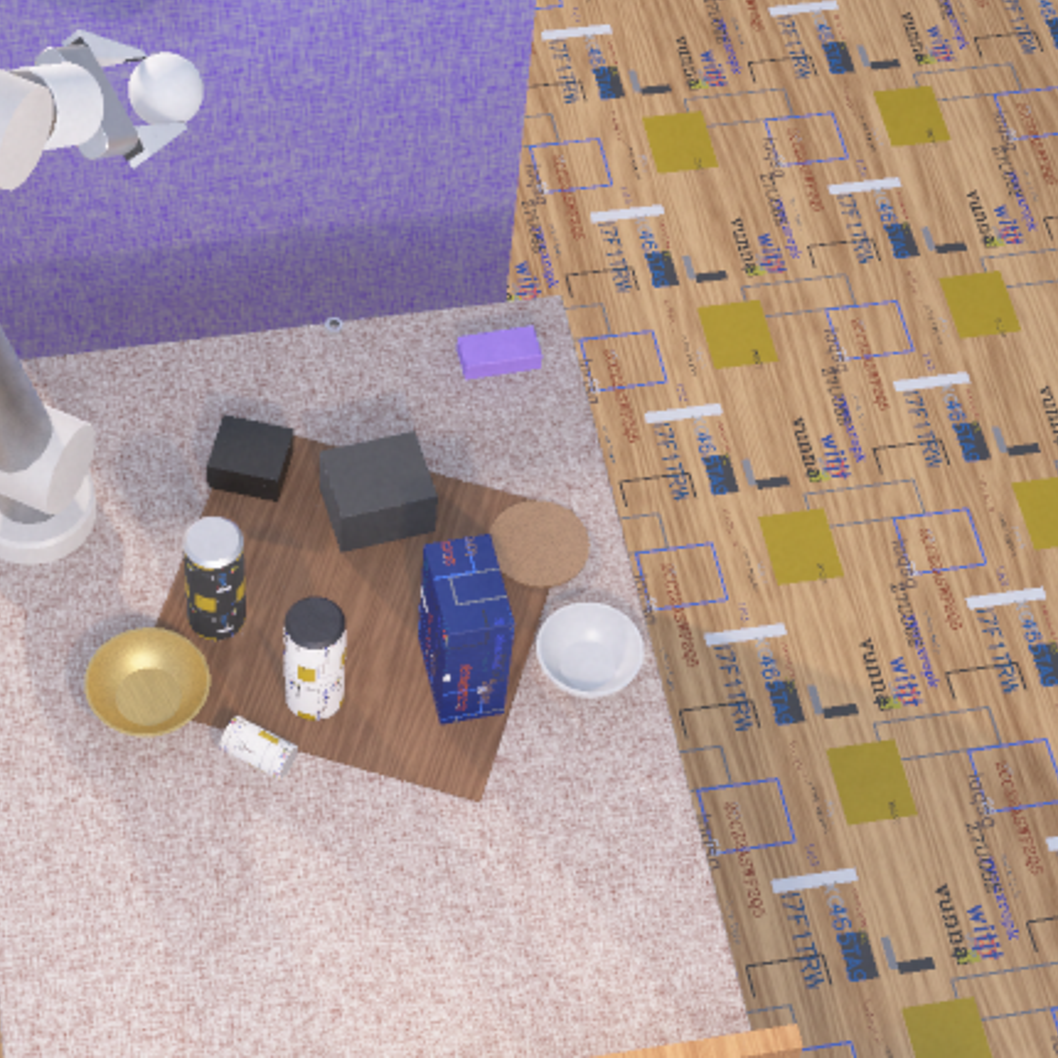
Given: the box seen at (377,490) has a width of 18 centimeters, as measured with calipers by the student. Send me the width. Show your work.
Physical span = 18.0 cm (from the question)
Answer: 18.0 cm
